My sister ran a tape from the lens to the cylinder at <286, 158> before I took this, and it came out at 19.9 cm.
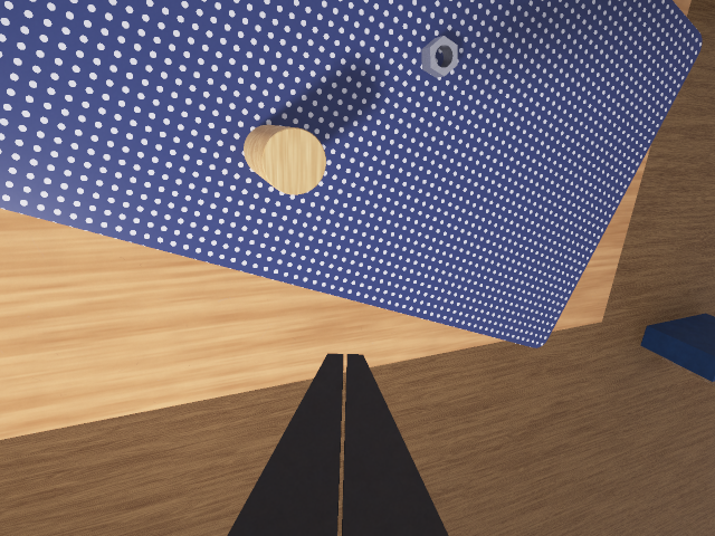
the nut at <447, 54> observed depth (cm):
27.9
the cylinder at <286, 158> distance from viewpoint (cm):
19.9
